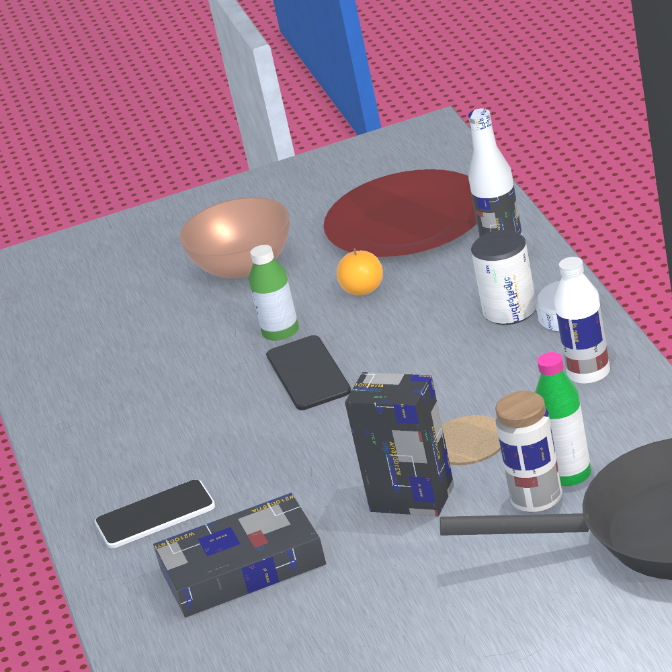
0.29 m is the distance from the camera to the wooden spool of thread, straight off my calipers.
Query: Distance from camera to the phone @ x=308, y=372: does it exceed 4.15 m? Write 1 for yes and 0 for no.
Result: 0
